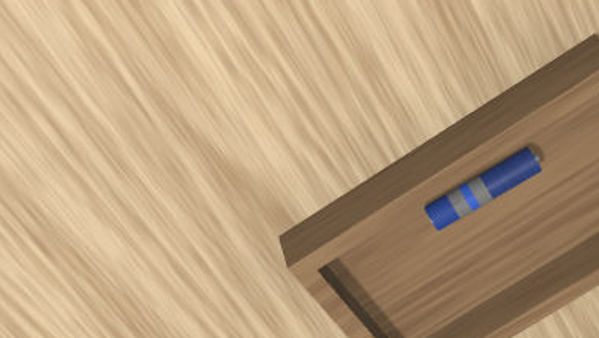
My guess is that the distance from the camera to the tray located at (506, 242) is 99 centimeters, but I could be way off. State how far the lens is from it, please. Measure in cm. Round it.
Approx. 42 centimeters.
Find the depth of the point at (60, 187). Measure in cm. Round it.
Approx. 37 centimeters.
